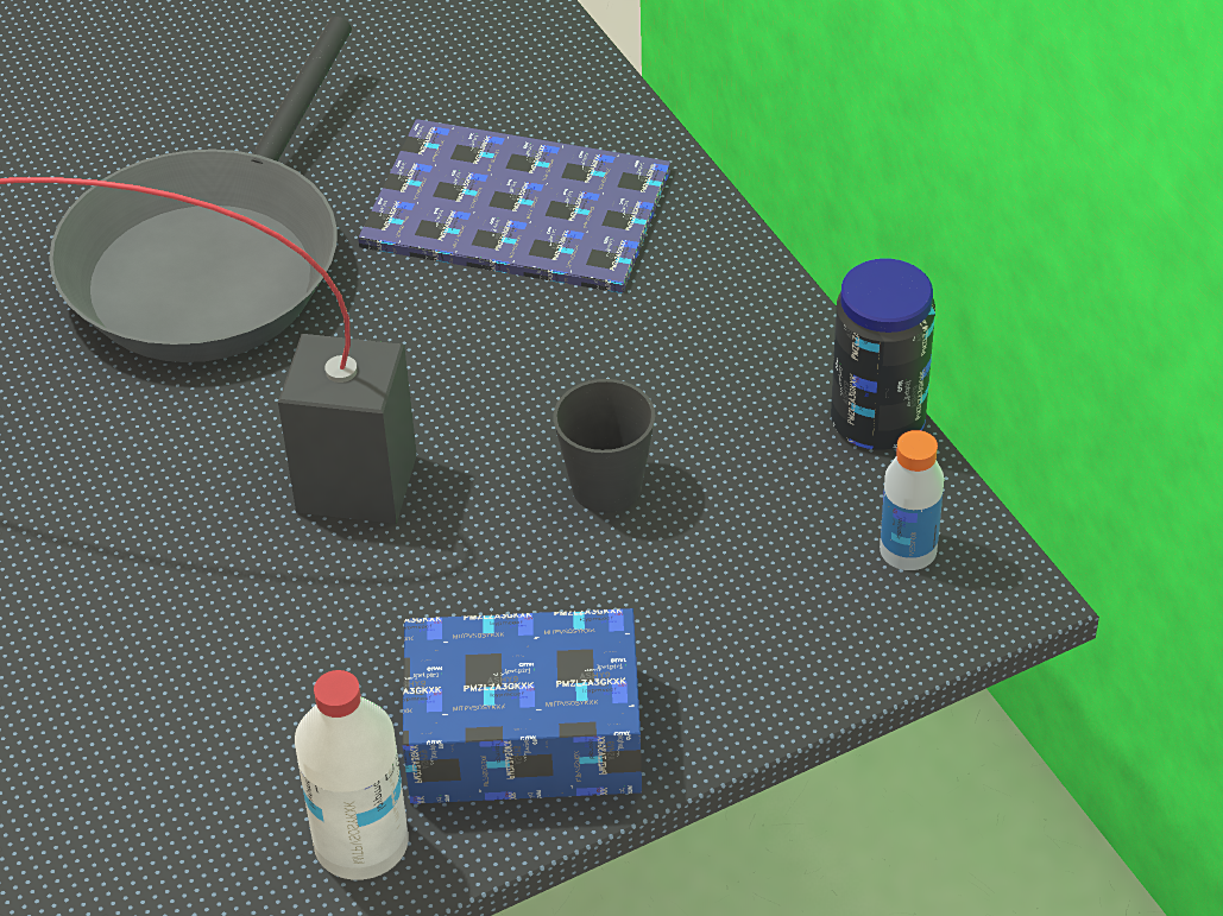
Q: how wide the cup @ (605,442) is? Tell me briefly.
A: 0.07 meters
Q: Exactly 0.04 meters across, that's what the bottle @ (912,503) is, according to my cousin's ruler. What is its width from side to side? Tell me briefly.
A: 0.04 meters wide.
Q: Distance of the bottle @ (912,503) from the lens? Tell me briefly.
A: 1.88 meters from the camera.
